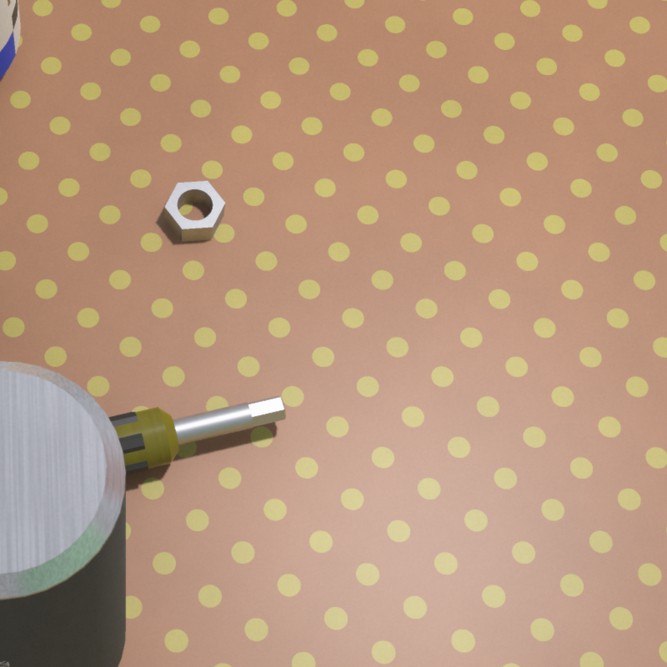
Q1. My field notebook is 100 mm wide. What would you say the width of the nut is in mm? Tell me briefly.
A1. Around 18 millimeters, I'd say.

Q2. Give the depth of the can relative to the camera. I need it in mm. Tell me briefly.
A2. Somewhere near 365 millimeters.

